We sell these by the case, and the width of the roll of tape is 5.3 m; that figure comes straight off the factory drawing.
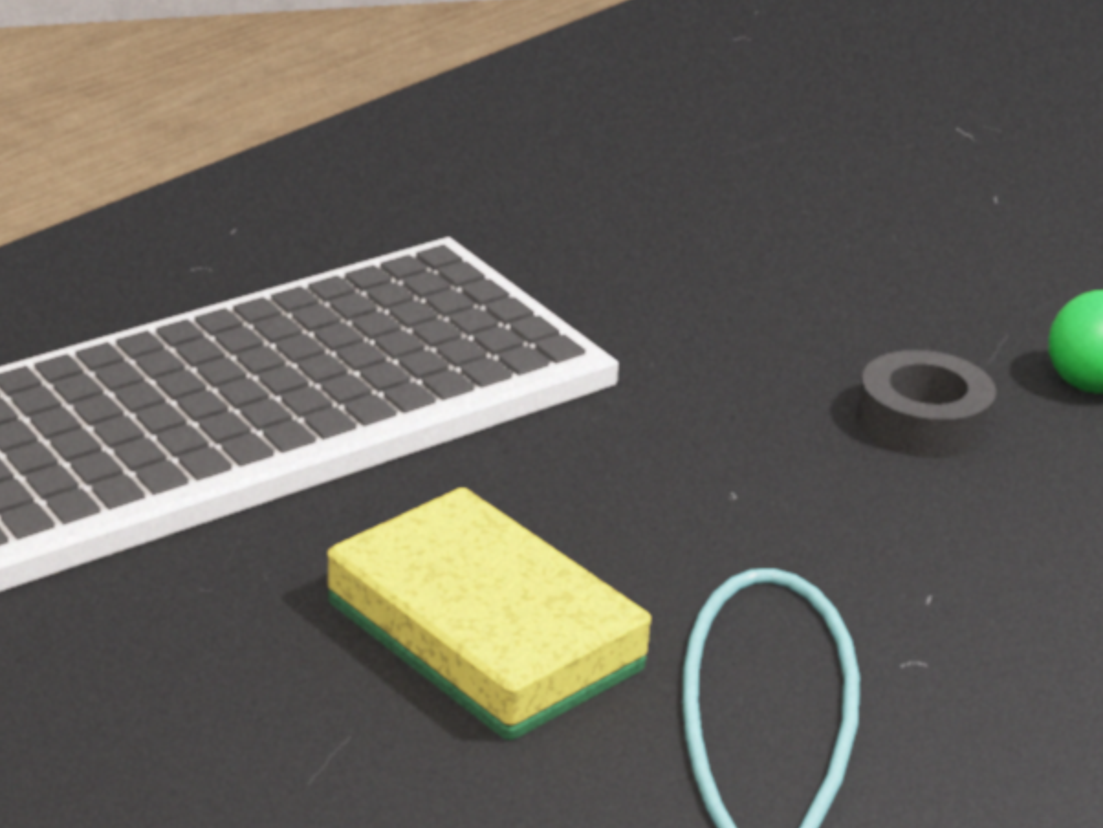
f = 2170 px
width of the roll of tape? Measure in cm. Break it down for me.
5.3 m can't be right, so I'll go by the picture.
Distance ≈ 88.3 cm
Edge pixels: (859, 391), (991, 417)
Size in pixels = √((991 − 859)² + (417 − 391)²) = 135 px
Physical size = distance × size in pixels ÷ focal length = 88.3 × 135 ÷ 2170 = 5.5 cm
